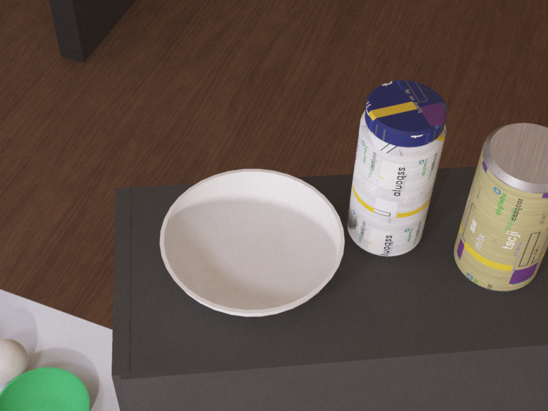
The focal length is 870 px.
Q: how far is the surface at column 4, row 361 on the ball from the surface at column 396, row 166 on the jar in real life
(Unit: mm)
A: 831 mm
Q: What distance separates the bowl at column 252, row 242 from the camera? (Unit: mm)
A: 689 mm
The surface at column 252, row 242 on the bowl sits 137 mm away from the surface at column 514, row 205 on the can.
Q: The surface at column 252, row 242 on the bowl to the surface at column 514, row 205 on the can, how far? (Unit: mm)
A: 137 mm
